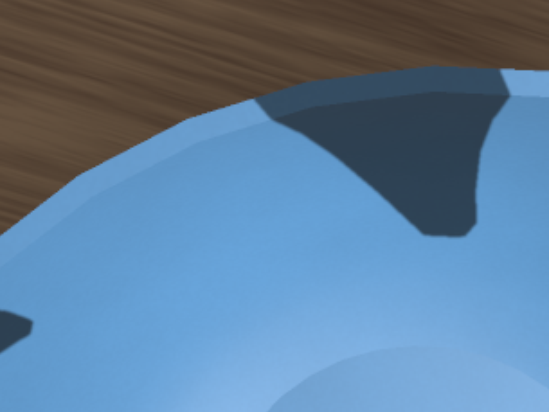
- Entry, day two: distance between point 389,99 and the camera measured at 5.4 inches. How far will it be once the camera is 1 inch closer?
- Going by the figure you gave, it's 4.4 inches.
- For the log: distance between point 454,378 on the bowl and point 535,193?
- Straight line: 1.7 inches.
